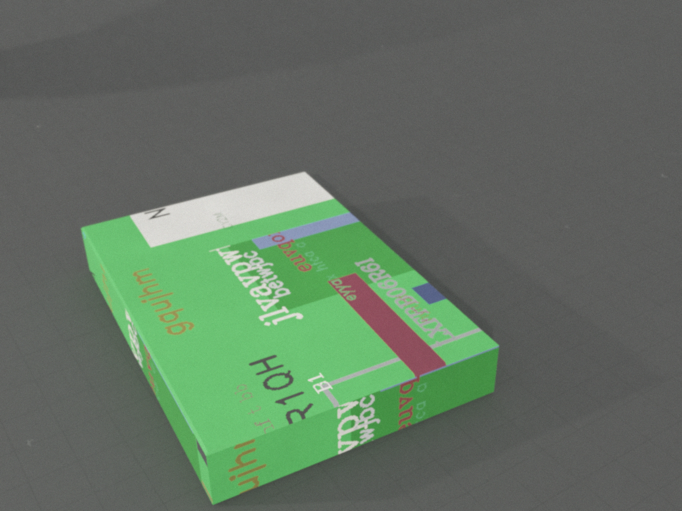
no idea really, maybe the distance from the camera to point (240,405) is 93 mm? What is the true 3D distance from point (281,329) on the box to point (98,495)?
74 mm
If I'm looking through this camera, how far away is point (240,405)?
242 mm
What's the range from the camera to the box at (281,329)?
272 mm
